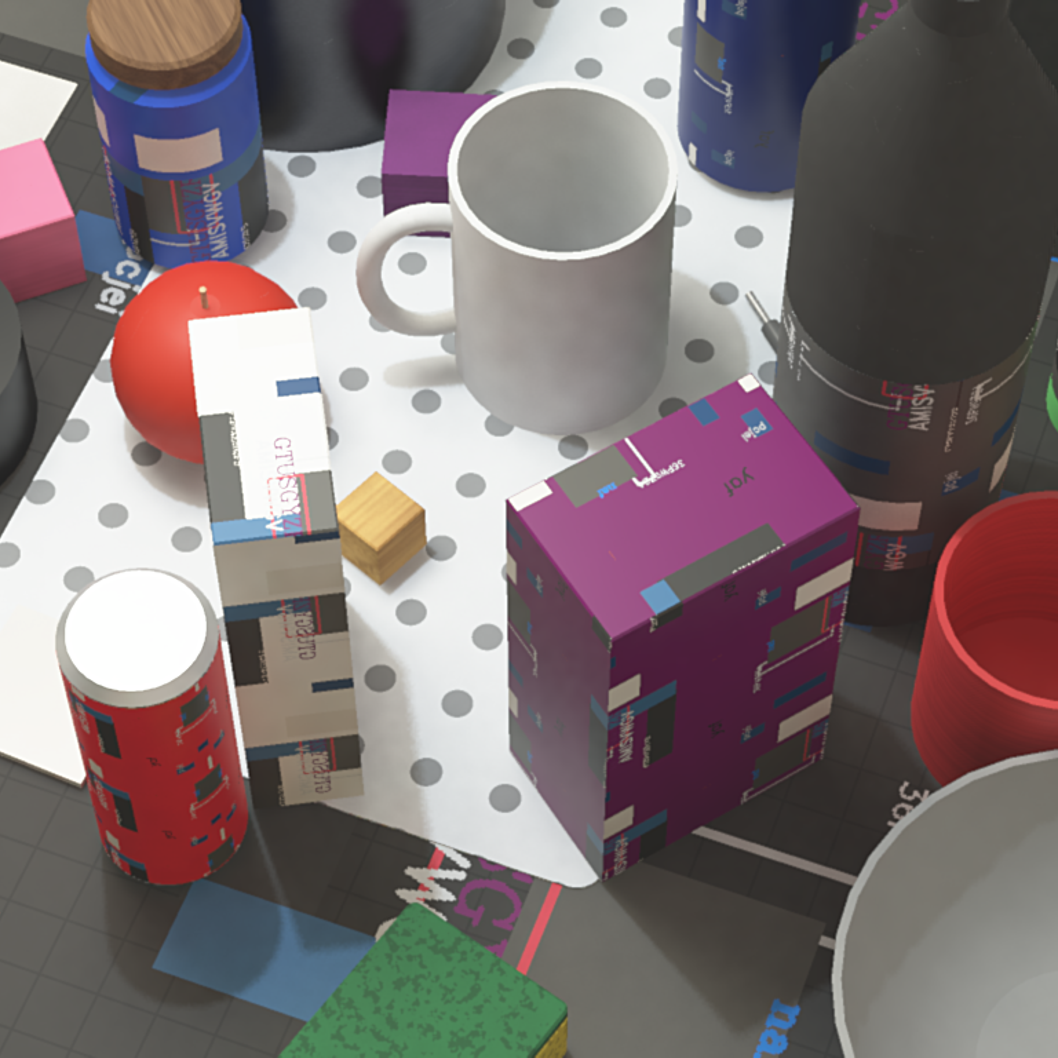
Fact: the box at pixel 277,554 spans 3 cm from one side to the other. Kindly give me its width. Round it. 3 cm
